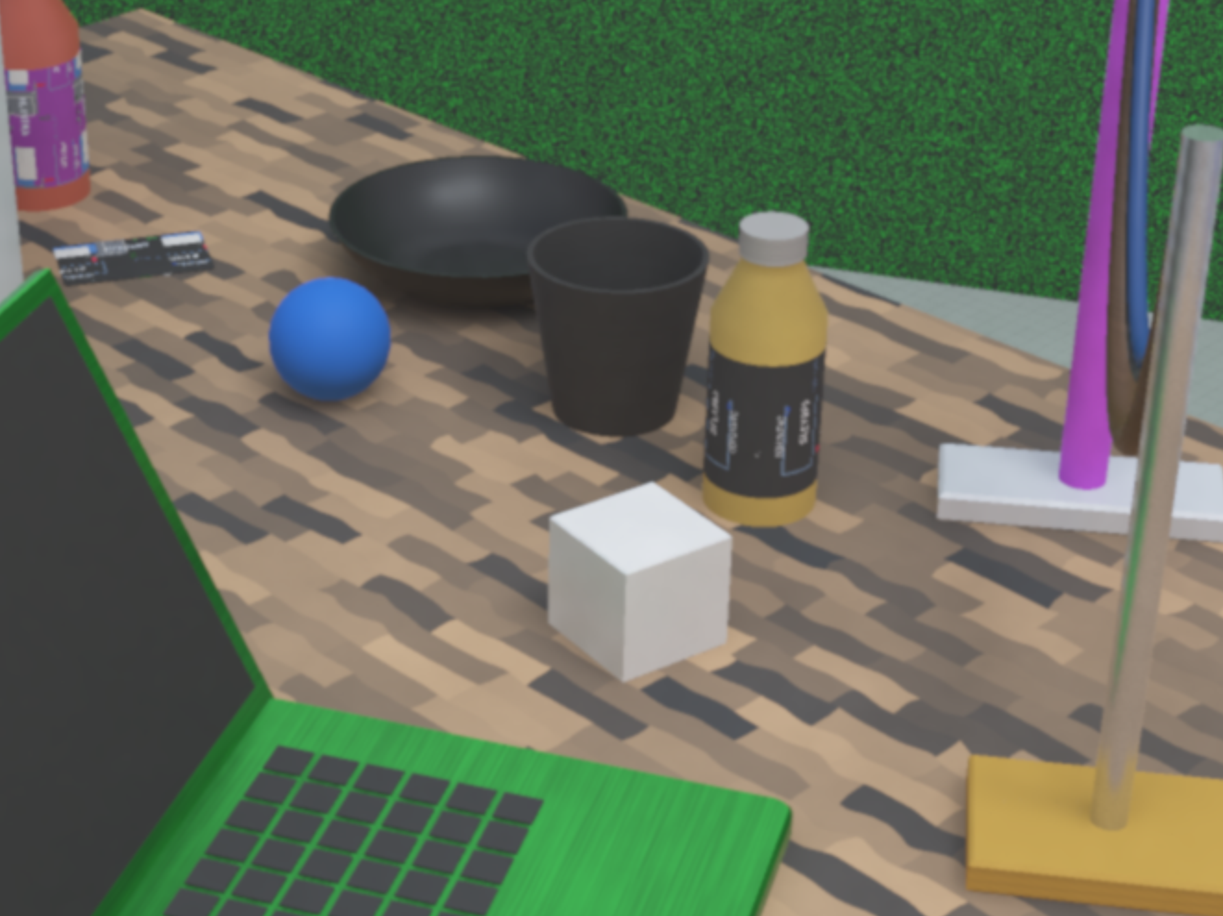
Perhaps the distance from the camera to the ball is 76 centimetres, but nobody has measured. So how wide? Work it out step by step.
Distance ≈ 129.2 cm
Opposite edges: (269, 339), (389, 339)
Apparent size = 389 - 269 = 120 px
Focal length ≈ 2590 px
Physical size = distance * apparent size / focal length = 129.2 * 120 / 2590 = 6.0 cm
